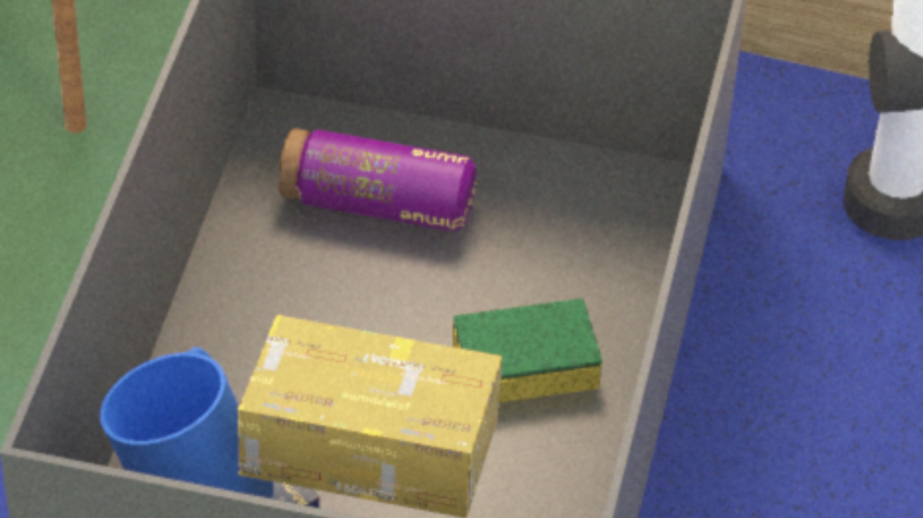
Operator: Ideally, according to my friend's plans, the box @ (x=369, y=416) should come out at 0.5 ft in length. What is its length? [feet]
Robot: The longest visible dimension of the box @ (x=369, y=416) is 0.6 ft.
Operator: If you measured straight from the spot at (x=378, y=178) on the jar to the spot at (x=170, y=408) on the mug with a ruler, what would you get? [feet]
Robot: The segment joining the spot at (x=378, y=178) on the jar and the spot at (x=170, y=408) on the mug has a length of 1.1 ft.
